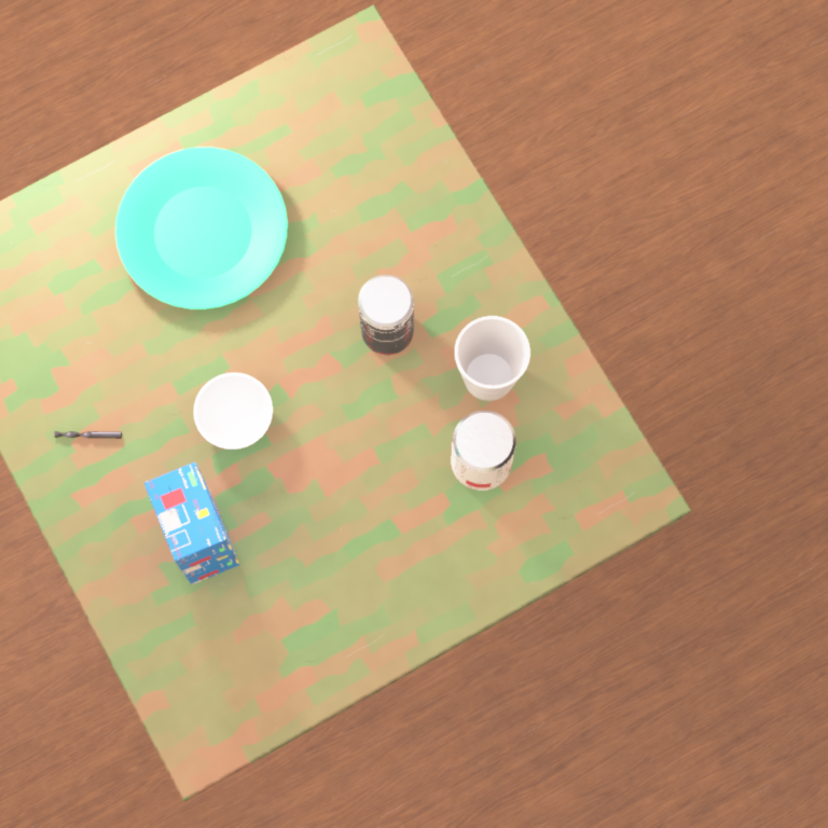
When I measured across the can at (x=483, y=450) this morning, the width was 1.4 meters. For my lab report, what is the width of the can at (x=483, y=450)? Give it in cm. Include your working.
1.4 meters can't be right, so I'll go by the picture.
Distance from the camera ≈ 214.4 cm
Opposite edges: (452, 450), (513, 450)
Size in the image = 513 − 452 = 61 px
Focal length ≈ 1840 px
True size = distance from the camera × size in the image / focal length = 214.4 × 61 / 1840 = 7.1 cm
